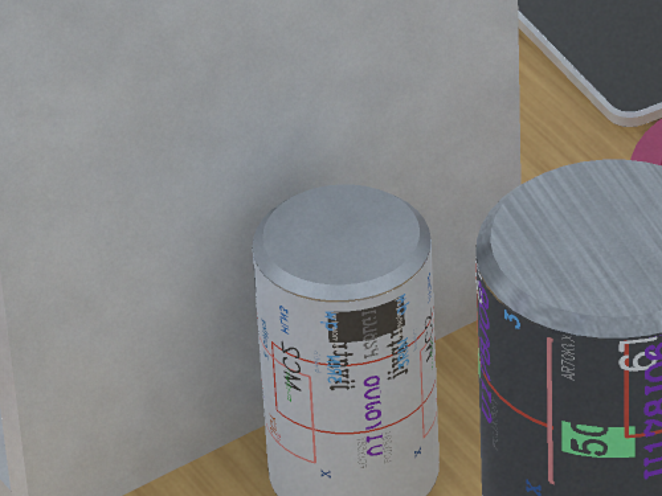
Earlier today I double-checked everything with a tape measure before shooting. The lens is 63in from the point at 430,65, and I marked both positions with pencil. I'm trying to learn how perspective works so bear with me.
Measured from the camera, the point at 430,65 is 63in away.
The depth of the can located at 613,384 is 43.7in.
